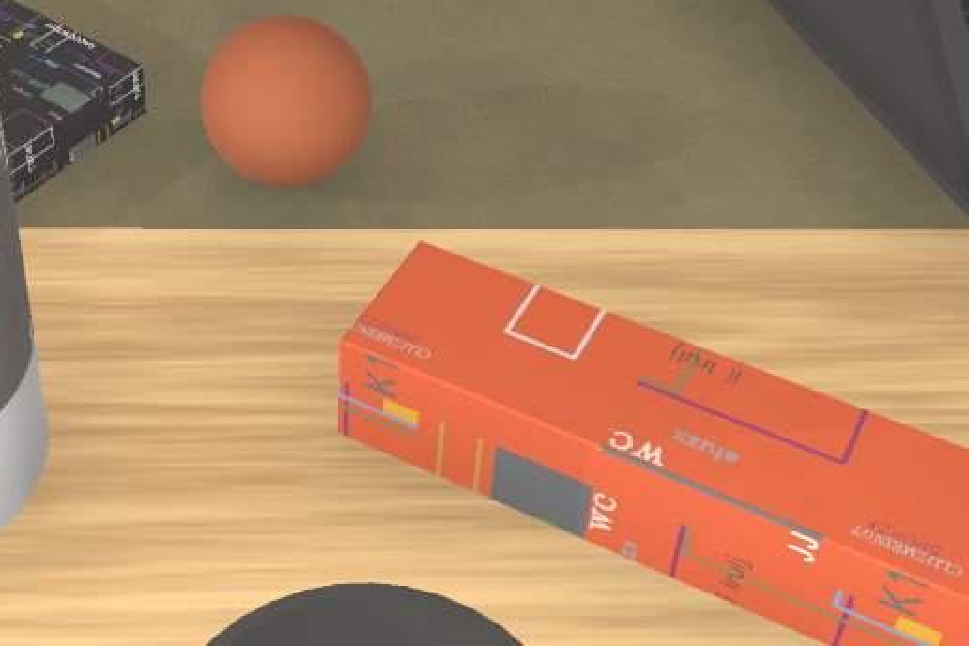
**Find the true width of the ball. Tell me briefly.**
2.1 inches, roughly.

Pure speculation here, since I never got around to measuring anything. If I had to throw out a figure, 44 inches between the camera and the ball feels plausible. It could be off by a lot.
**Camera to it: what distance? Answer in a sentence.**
I'd say 20.1 inches.

